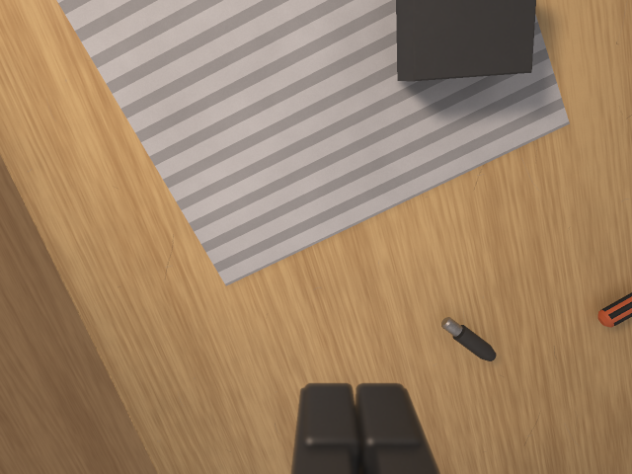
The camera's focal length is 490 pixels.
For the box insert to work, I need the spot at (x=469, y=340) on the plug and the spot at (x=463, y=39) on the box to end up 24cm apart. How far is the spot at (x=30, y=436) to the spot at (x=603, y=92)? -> The distance is about 126.5cm.
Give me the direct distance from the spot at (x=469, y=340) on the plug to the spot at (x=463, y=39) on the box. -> ~20.1cm
